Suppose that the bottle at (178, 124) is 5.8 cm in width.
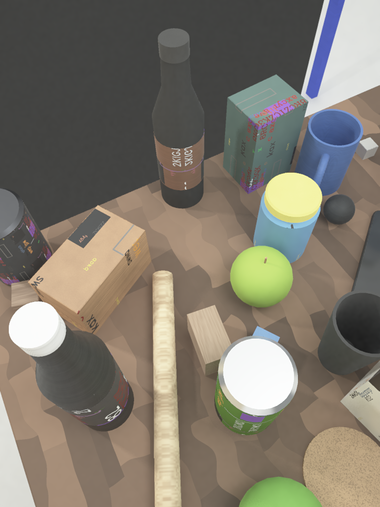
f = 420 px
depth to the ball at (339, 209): 53.5 cm
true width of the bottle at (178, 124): 5.8 cm
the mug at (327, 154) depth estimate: 52.1 cm
